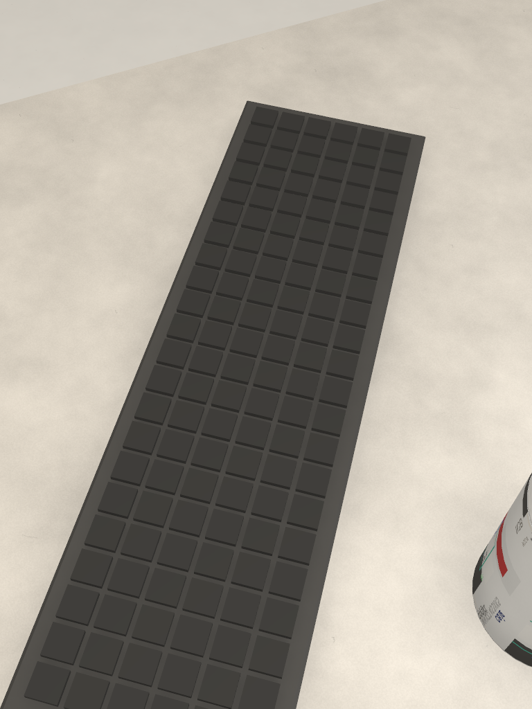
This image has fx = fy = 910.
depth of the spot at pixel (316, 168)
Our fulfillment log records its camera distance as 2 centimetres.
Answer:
2 centimetres can't be right. It looks like about 60.7 centimetres.
